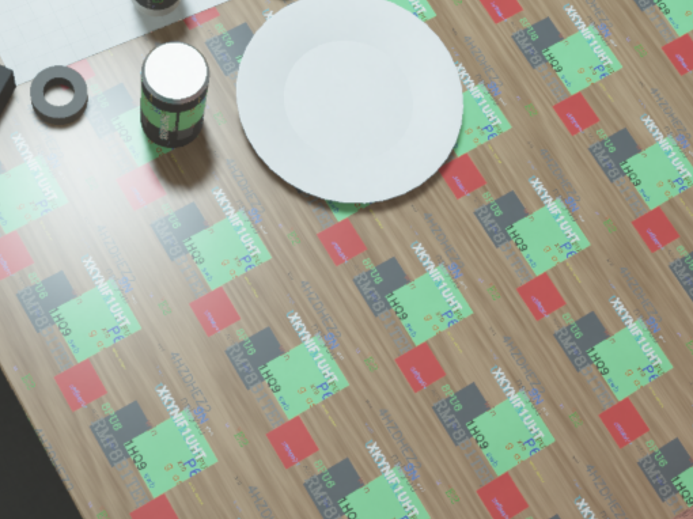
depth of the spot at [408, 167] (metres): 1.4
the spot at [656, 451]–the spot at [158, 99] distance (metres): 0.61
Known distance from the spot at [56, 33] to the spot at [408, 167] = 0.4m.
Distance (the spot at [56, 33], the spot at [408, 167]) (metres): 0.4
